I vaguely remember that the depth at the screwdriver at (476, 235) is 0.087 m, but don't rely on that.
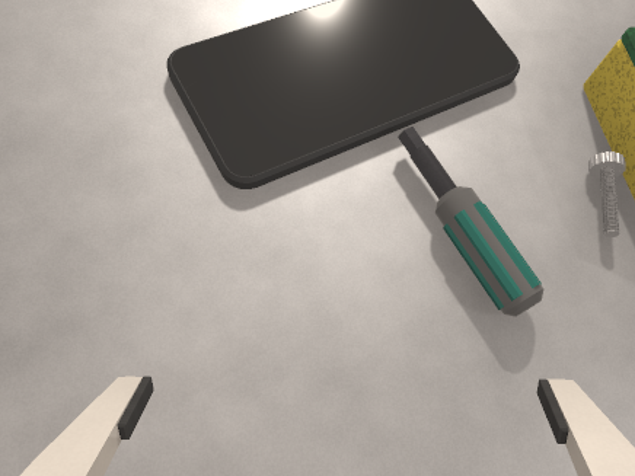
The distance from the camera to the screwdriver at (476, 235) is 0.208 m.
